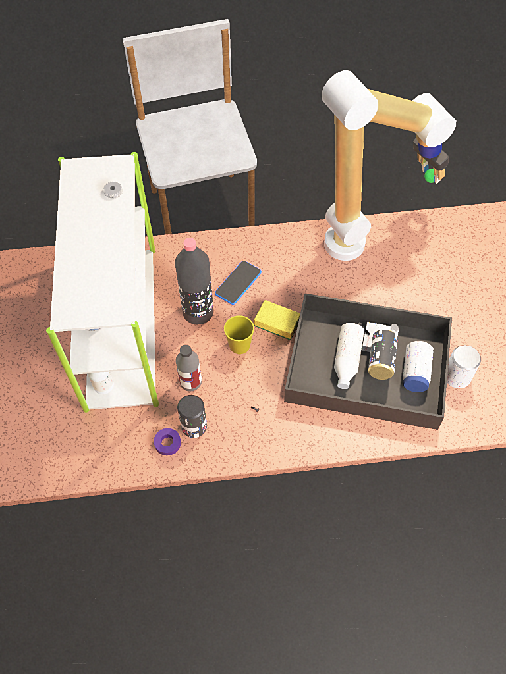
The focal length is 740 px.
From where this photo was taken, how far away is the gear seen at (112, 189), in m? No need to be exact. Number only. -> 1.8
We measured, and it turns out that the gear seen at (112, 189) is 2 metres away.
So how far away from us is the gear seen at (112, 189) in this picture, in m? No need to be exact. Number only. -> 2
